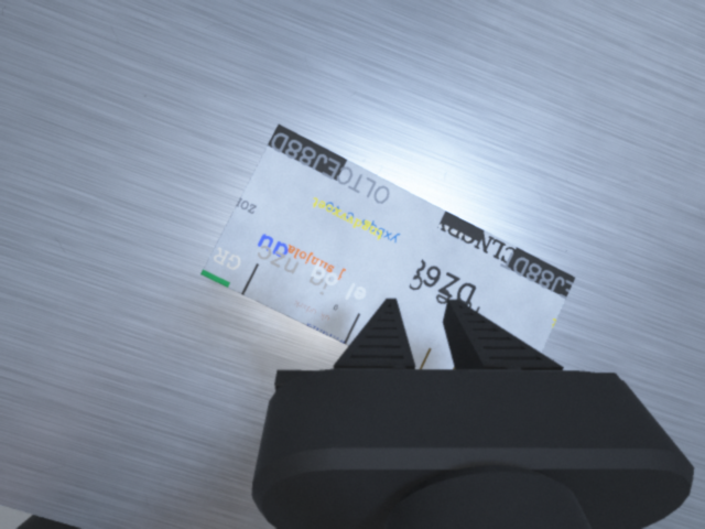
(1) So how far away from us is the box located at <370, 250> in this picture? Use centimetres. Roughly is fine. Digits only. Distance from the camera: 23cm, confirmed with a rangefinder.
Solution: 23
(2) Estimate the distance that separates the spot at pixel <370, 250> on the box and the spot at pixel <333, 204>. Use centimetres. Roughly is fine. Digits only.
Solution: 4
